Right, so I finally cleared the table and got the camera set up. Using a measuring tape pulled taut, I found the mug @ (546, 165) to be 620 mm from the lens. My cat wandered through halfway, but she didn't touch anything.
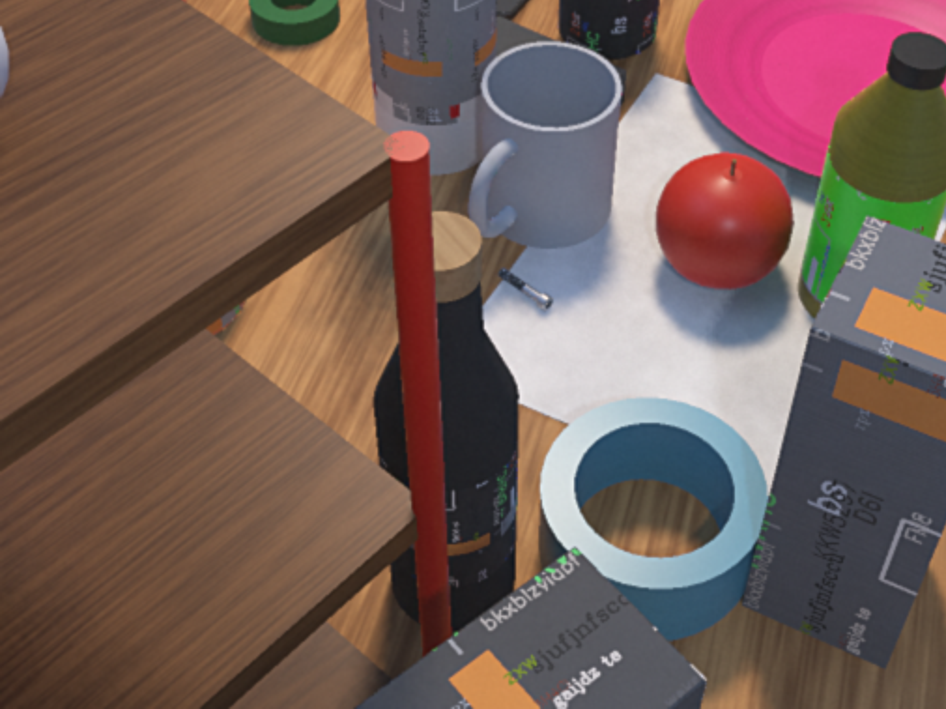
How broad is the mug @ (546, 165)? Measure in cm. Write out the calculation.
Depth = 62.0 cm (your figure)
Opposite edges: (483, 137), (615, 152)
Apparent size = √((615 − 483)² + (152 − 137)²) = 133 px
Focal length ≈ 1410 px
Real size = depth × apparent size / focal length = 62.0 × 133 / 1410 = 5.8 cm
